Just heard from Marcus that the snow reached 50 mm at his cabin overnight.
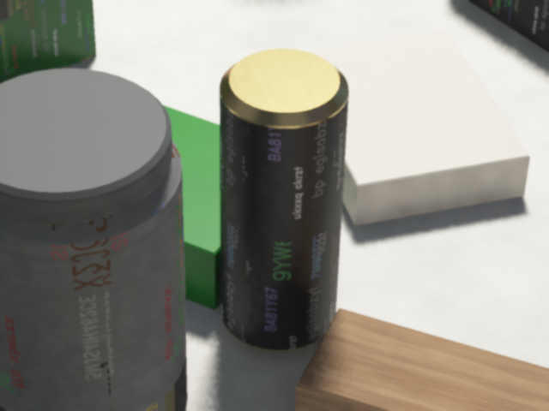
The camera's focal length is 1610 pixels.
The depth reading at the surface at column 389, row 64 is 853 mm.
